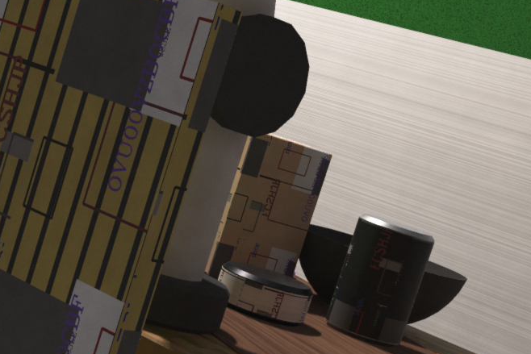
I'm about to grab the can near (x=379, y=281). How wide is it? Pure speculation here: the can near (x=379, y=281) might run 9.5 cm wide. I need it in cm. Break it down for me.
Distance ≈ 120.9 cm
Opposite edges: (342, 269), (416, 293)
Span in the image = sqrt((416 - 342)^2 + (293 - 269)^2) = 78 px
Focal length ≈ 1310 px
Real span = distance * span in the image / focal length = 120.9 * 78 / 1310 = 7.2 cm
